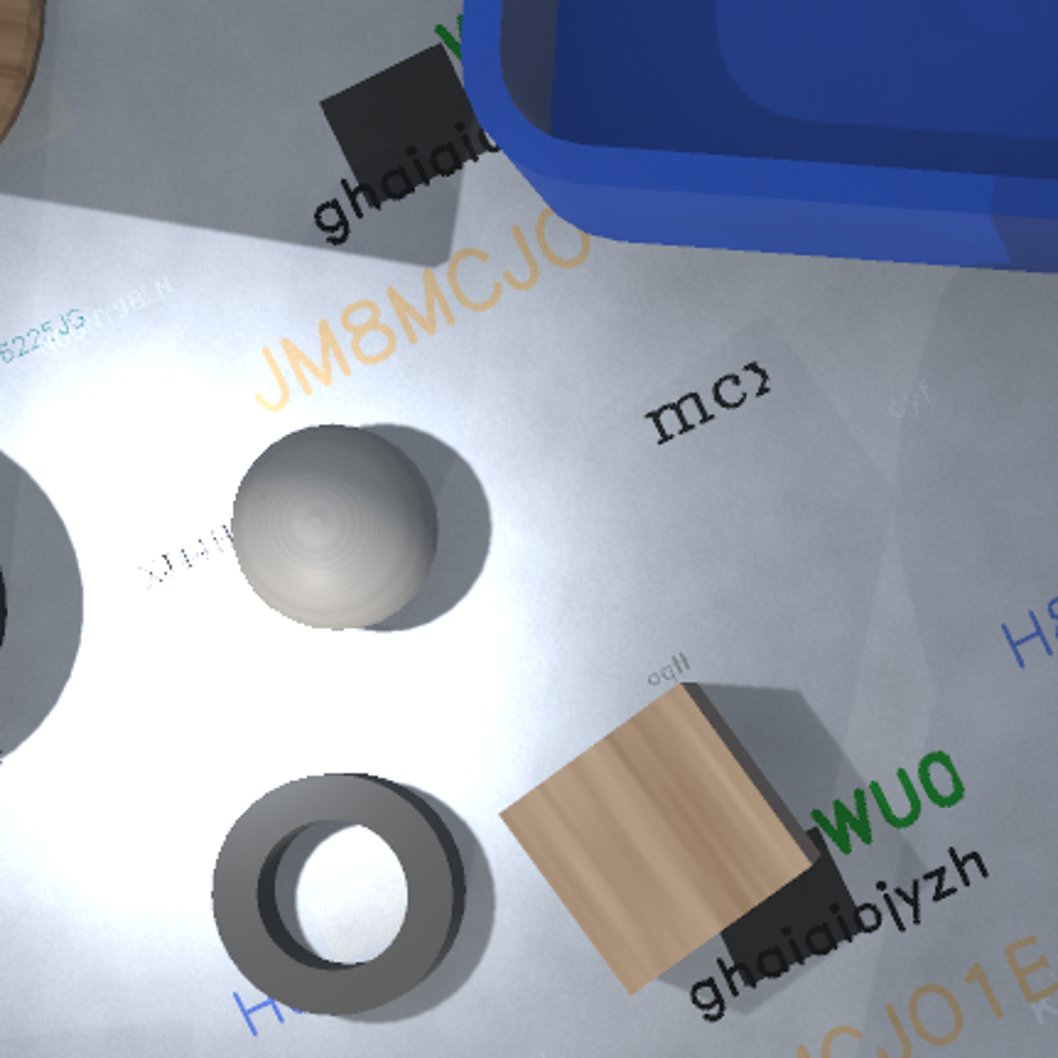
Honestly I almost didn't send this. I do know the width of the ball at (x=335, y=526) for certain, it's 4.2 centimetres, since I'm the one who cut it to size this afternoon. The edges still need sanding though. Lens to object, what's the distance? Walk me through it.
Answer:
Real span ≈ 4.2 cm (as stated)
Opposite edges: (262, 454), (407, 600)
Span in the image = √((407 − 262)² + (600 − 454)²) = 206 px
Focal length ≈ 3360 px
Depth = focal length × real span / span in the image = 3360 × 4.2 / 206 = 68.5 cm
